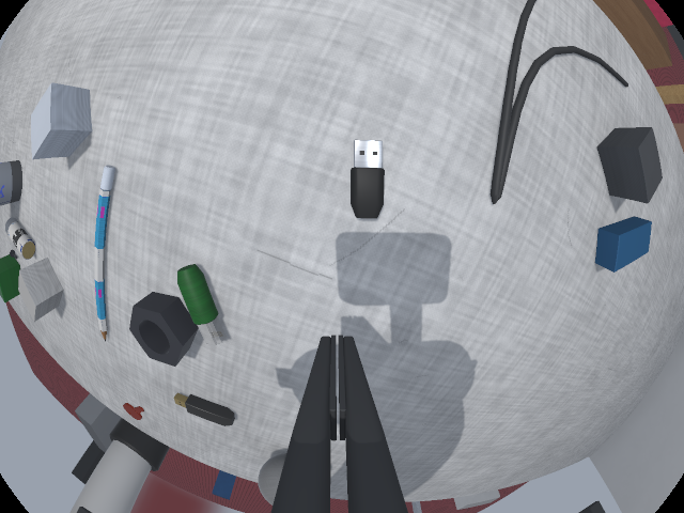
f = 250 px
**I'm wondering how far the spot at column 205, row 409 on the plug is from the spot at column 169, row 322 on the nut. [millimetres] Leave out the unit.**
86

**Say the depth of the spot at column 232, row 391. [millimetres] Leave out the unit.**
149

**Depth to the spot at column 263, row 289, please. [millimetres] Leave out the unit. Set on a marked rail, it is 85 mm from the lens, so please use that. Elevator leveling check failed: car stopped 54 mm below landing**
85

